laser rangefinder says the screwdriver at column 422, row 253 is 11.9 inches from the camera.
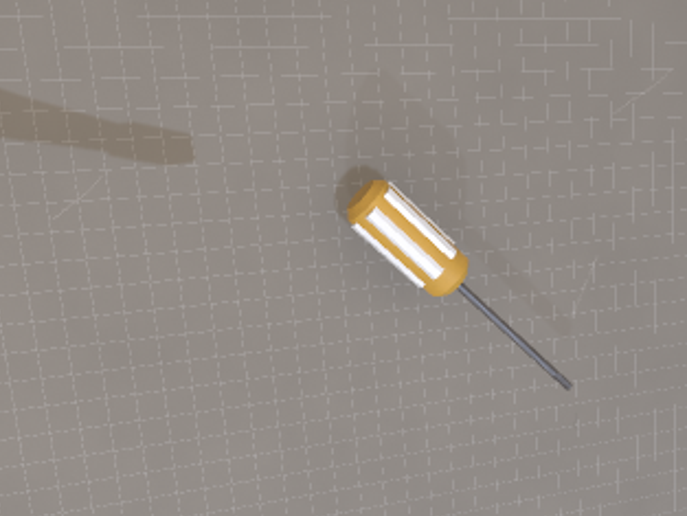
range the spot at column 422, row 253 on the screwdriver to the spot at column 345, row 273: 1.1 inches
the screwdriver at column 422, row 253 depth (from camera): 11.9 inches
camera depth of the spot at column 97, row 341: 11.8 inches
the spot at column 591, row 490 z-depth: 13.6 inches
